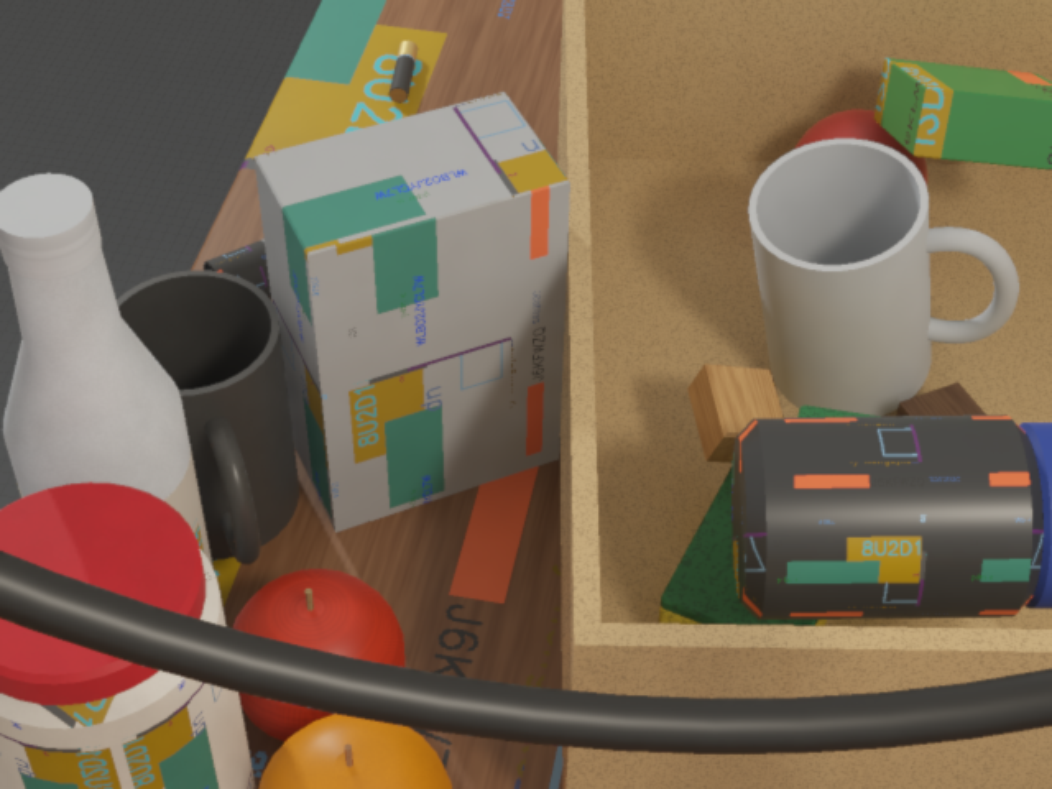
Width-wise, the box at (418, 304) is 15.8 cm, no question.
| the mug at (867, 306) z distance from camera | 97.7 cm |
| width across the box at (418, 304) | 15.8 cm |
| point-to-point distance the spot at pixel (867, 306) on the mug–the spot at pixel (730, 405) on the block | 9.6 cm |
